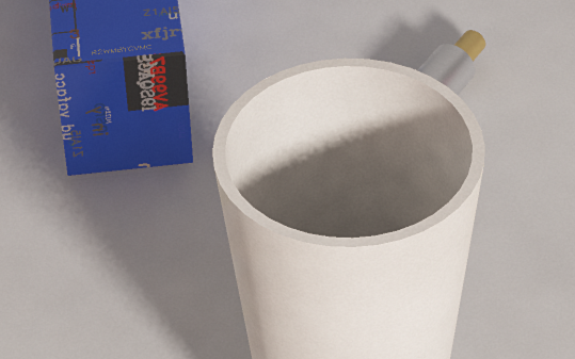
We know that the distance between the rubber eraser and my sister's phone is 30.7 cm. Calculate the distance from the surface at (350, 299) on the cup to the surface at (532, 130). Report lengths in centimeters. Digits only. 18.2
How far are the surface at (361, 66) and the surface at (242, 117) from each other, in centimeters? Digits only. 3.4
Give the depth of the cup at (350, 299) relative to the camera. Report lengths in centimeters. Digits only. 56.4
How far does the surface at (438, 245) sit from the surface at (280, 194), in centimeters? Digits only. 6.4
